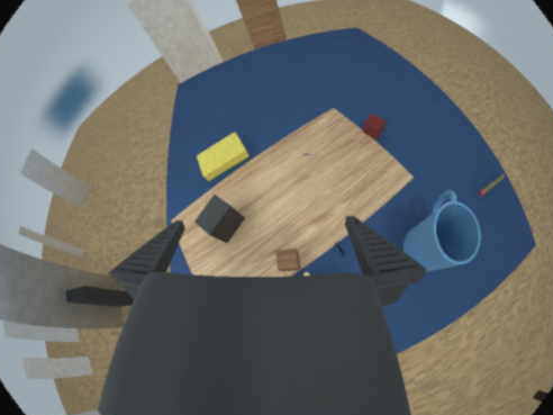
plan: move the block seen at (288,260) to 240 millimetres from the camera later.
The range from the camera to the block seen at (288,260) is 281 millimetres.
